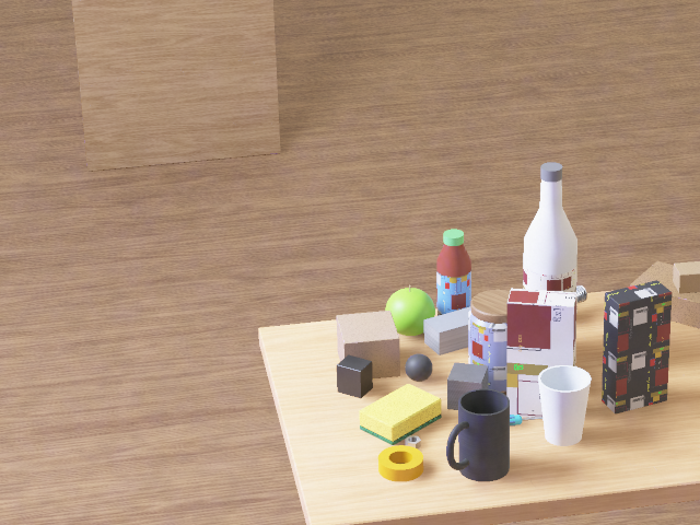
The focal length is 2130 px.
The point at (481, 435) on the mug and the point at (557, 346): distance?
0.6 ft
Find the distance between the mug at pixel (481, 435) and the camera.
9.1 ft
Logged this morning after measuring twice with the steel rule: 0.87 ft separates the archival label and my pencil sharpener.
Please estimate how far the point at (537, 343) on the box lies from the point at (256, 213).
9.2 ft
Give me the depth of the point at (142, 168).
19.5 ft
